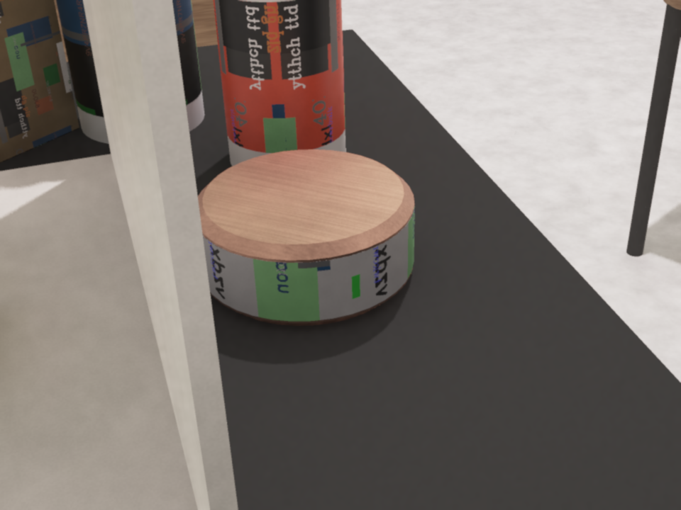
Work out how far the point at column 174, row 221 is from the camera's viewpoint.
It's 0.152 metres away.
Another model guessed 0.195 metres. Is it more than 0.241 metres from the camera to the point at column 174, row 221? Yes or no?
No
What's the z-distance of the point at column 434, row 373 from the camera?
Its depth is about 0.303 metres.
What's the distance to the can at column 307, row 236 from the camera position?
Its depth is about 0.314 metres.
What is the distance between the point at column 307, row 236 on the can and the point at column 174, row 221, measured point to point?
0.164 metres or so.
